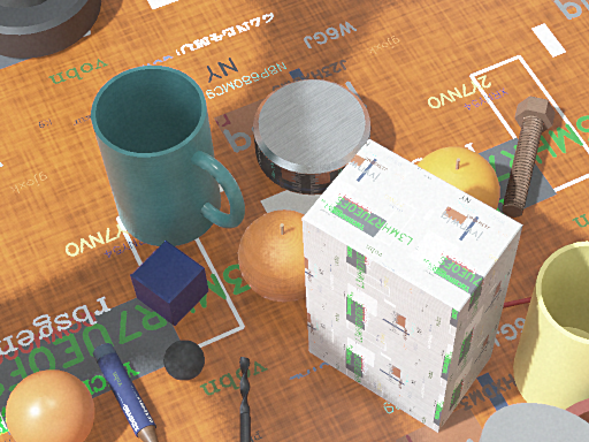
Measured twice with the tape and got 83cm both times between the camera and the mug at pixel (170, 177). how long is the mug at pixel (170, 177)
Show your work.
Depth ≈ 83.0 cm (from the question)
Edges: (135, 68), (191, 240)
Span in the image = sqrt((191 - 135)^2 + (240 - 68)^2) = 181 px
Focal length ≈ 1210 px
Actual span = depth * span in the image / focal length = 83.0 * 181 / 1210 = 12.4 cm
